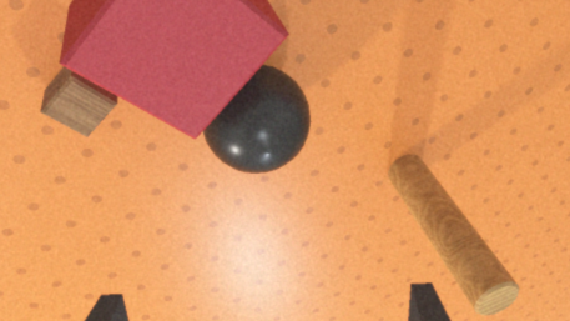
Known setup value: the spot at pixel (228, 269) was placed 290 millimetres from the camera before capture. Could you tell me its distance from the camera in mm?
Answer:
290 mm
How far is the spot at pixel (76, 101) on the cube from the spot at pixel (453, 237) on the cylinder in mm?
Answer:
164 mm
